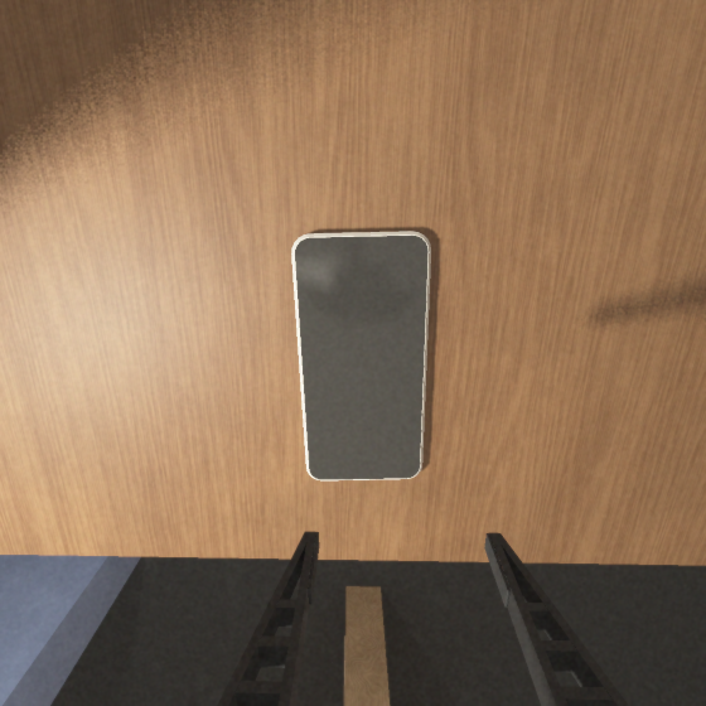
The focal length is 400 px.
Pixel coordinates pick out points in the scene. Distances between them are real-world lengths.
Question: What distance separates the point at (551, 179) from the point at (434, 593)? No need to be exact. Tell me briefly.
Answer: roughly 64 inches

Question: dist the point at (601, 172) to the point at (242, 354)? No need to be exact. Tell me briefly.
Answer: They're about 9 inches apart.

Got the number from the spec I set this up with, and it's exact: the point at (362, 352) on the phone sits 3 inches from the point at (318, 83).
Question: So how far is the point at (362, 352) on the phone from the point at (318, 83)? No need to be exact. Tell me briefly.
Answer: Straight line: 3 inches.

